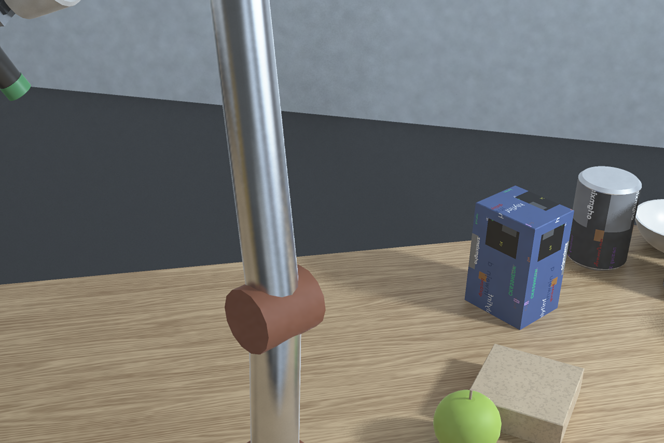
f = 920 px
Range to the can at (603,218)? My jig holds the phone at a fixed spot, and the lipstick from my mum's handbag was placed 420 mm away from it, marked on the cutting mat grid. 1088 mm
